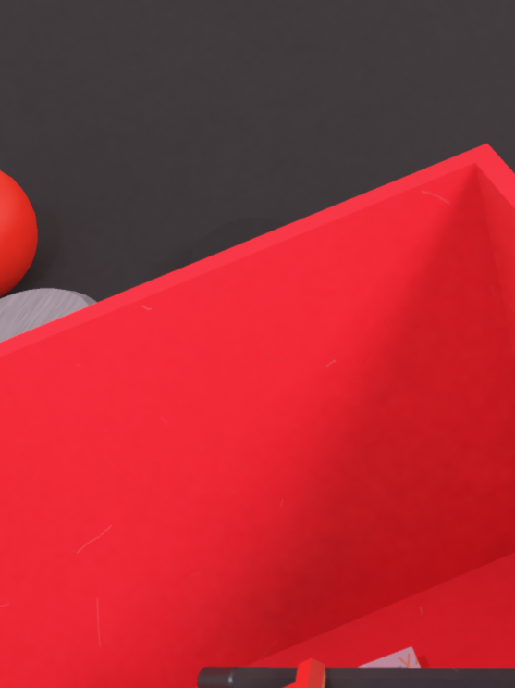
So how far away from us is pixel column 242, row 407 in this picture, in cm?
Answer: Around 44.5 cm.
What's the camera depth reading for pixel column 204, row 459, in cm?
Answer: Around 45.2 cm.
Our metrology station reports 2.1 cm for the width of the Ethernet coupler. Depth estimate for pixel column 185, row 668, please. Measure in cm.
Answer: Around 50.5 cm.
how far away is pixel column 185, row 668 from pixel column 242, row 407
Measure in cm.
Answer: Around 11.5 cm.
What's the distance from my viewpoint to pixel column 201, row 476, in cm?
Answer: Around 45.6 cm.
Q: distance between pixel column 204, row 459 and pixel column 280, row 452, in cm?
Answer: Around 2.5 cm.
